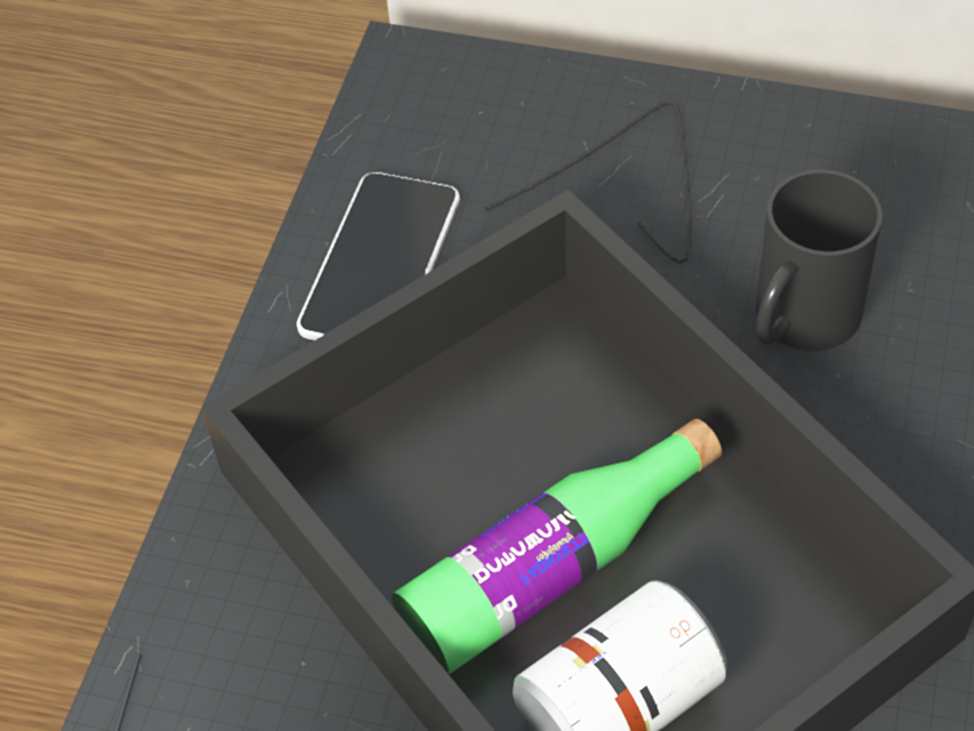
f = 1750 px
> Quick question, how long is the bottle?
0.234m, roughly.
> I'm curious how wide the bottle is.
About 0.058m.
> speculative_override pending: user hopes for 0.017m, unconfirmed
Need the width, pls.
About 0.058m.
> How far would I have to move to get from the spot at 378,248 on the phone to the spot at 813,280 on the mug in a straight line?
approx 0.325m
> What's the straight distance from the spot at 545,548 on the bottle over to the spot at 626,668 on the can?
I get 0.102m.
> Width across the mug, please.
Just about 0.074m.
